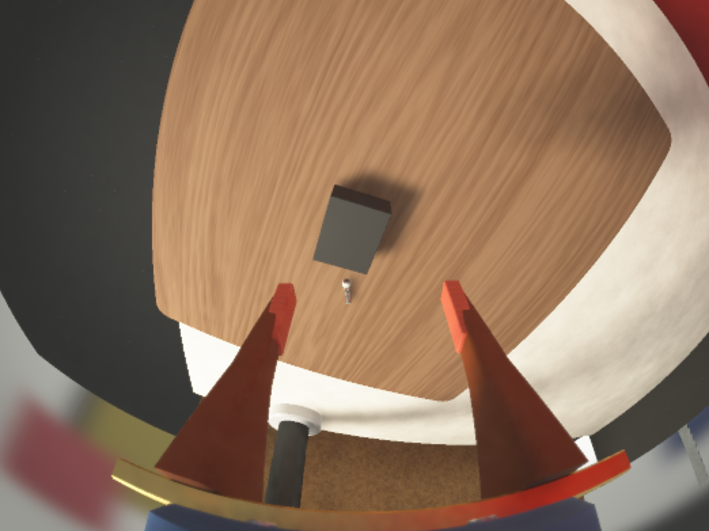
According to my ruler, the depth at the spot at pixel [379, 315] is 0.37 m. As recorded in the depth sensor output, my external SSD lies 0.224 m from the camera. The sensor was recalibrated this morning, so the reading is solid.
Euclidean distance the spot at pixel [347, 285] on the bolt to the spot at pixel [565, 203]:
0.273 m
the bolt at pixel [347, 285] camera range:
0.33 m
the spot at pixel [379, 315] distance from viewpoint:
0.37 m
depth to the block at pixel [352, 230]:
0.265 m
